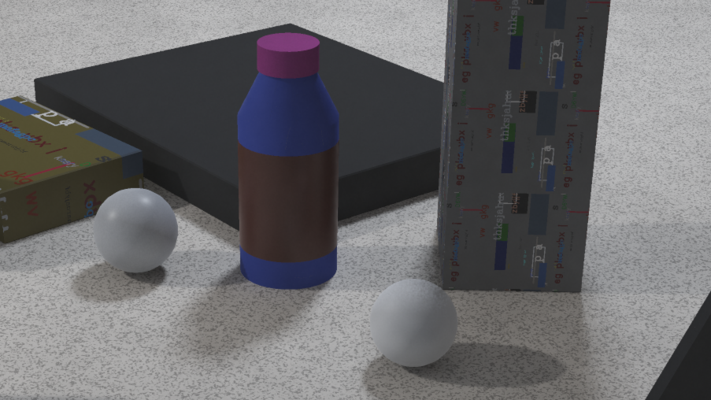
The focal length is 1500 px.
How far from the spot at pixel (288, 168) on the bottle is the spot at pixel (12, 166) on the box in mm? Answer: 178 mm
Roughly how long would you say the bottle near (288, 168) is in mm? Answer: 126 mm
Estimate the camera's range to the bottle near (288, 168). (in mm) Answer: 719 mm
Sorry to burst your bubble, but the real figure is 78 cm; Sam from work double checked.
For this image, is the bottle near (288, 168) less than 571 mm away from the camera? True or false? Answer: false
